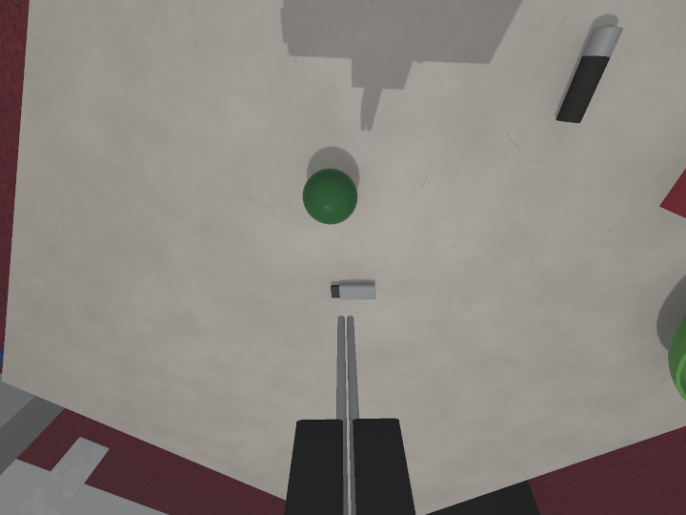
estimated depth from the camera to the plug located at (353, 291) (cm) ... 28.8
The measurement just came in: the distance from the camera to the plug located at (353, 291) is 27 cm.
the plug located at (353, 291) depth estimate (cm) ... 27
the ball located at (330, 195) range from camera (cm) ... 19.3
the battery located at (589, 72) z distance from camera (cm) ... 16.6
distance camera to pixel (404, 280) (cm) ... 26.8
